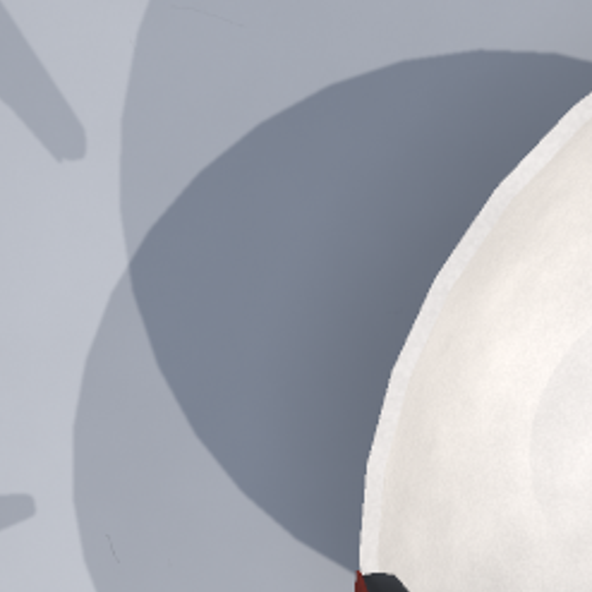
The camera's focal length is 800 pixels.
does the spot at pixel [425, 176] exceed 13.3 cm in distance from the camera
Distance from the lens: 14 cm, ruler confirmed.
yes
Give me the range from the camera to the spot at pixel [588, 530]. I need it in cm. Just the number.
14.6
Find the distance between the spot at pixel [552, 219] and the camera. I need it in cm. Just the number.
12.5
